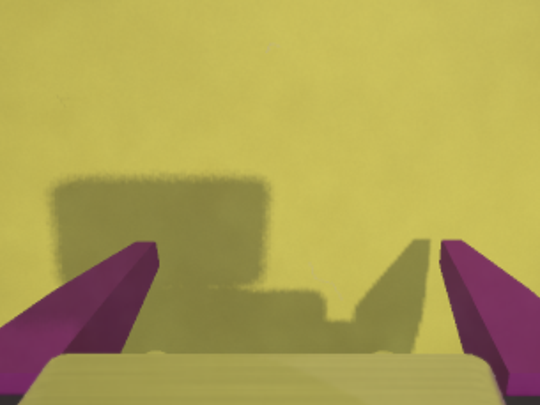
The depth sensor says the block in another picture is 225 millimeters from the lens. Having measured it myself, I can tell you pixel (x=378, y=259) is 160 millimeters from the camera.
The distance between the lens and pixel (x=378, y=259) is 160 millimeters.
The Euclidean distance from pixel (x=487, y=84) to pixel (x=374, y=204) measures 44 millimeters.
